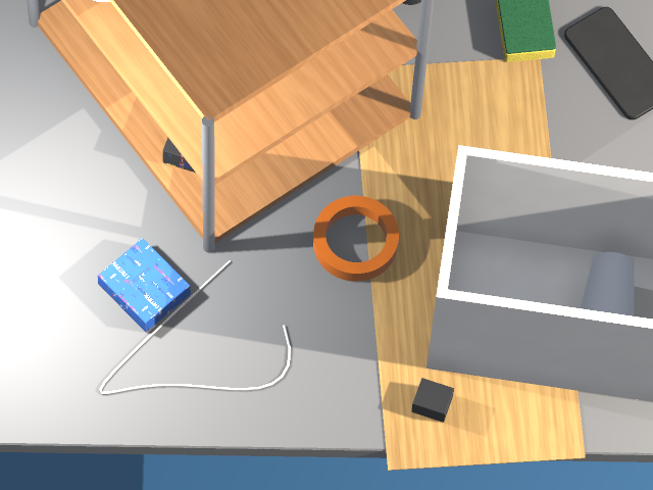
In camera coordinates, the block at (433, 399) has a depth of 4.42 metres.
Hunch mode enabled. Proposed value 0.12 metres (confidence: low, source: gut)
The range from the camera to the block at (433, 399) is 4.42 metres.
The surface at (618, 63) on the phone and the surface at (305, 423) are 0.63 metres apart.
